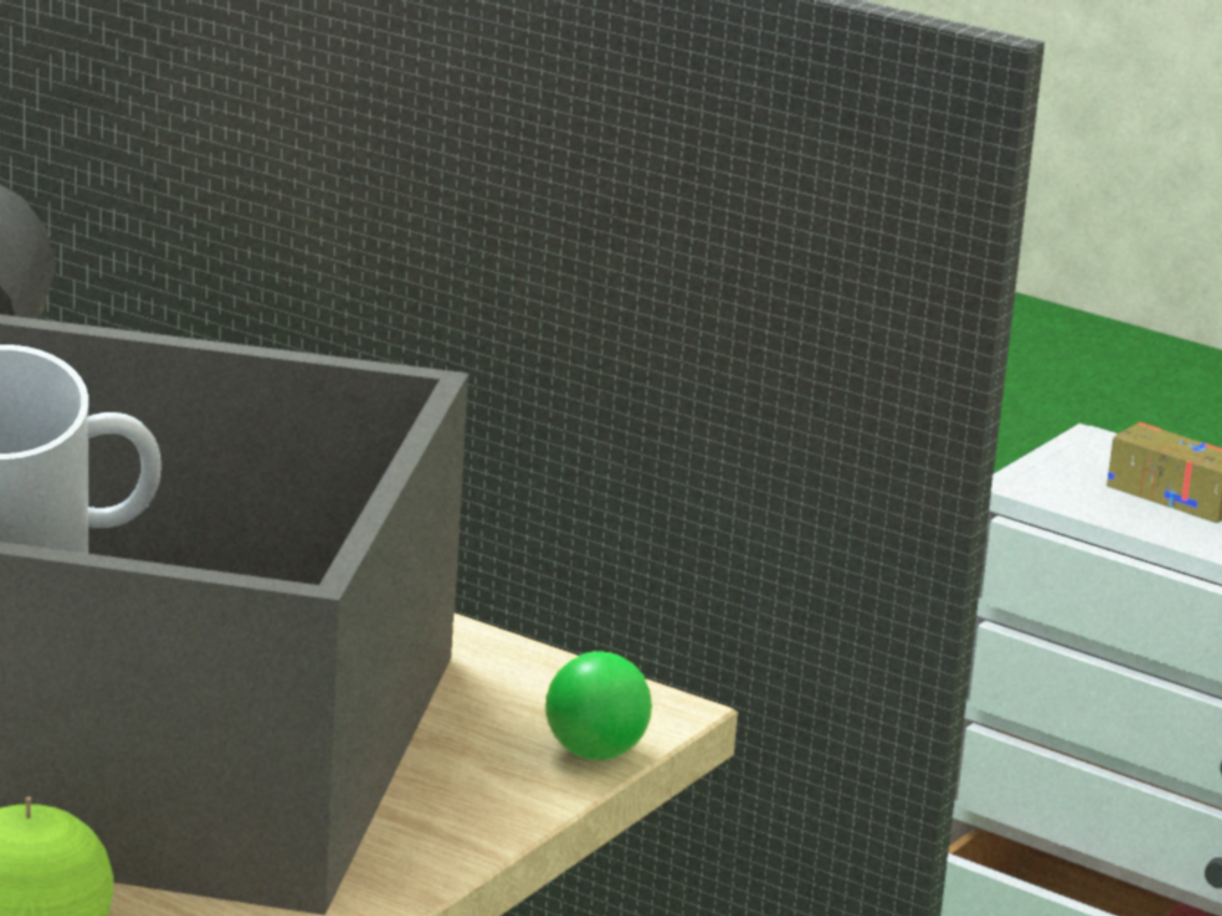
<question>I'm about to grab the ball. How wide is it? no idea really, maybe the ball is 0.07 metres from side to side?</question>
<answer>Approximately 0.06 metres</answer>
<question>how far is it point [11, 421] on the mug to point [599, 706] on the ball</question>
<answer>Approximately 0.34 metres</answer>
